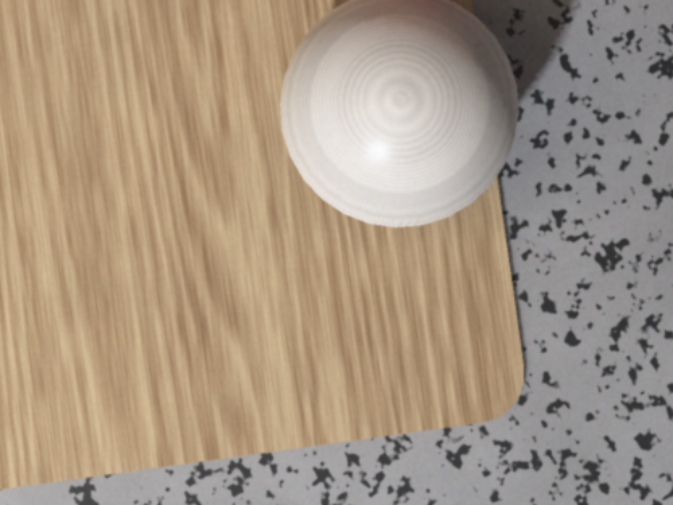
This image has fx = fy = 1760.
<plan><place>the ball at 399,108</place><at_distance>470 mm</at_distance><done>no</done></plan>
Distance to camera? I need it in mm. about 390 mm
